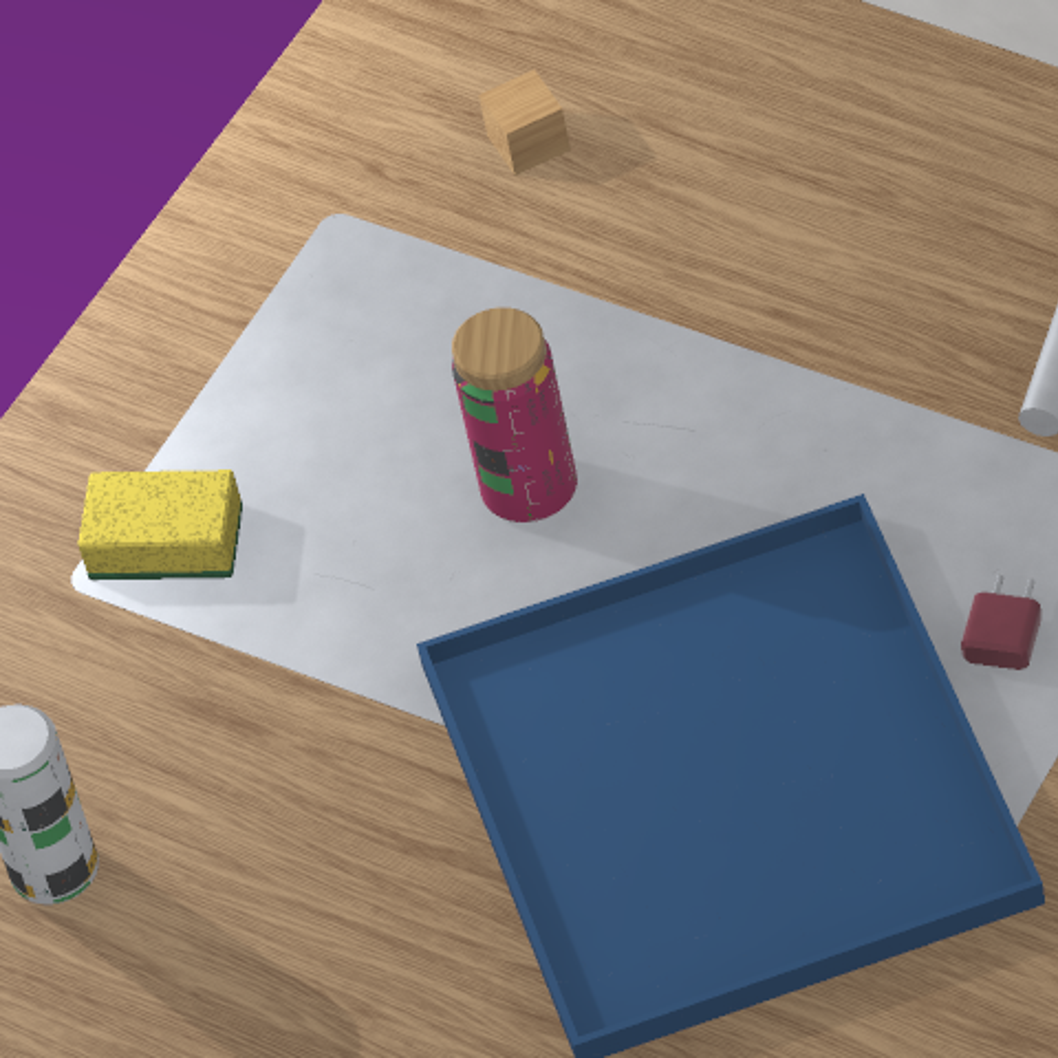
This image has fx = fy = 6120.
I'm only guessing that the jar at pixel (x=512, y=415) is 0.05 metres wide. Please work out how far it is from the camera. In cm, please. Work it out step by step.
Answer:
True span ≈ 5.9 cm
Endpoints: (465, 426), (561, 403)
Span in pixels = √((561 - 465)² + (426 - 403)²) = 99 px
Distance from the camera = focal length × true span / span in pixels = 6120 × 5.9 / 99 = 364.7 cm
